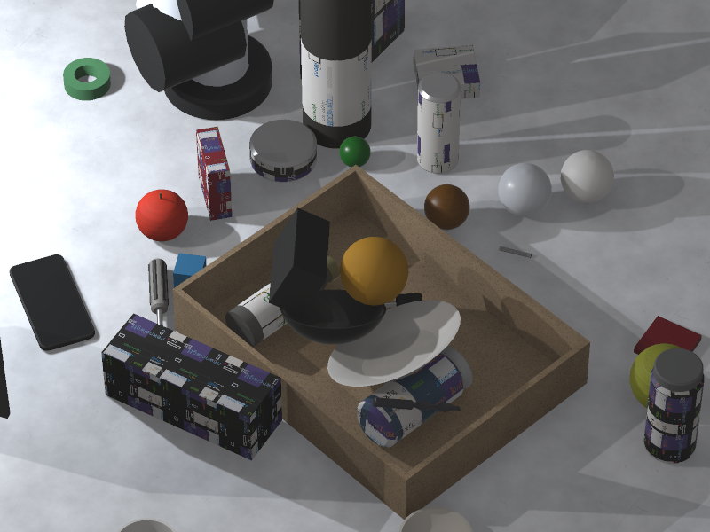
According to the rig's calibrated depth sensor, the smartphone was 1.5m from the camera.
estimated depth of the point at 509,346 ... 3.72m
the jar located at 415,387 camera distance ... 3.6m
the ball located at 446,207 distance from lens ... 3.81m
